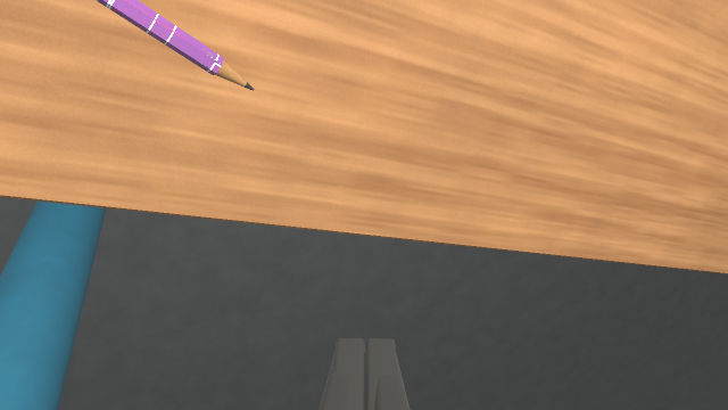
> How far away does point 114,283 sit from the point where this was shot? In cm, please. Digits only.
105.9
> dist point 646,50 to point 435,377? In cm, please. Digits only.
151.8
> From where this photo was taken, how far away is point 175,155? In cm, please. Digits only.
19.6
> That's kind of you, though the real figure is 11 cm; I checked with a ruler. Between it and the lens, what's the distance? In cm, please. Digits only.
11
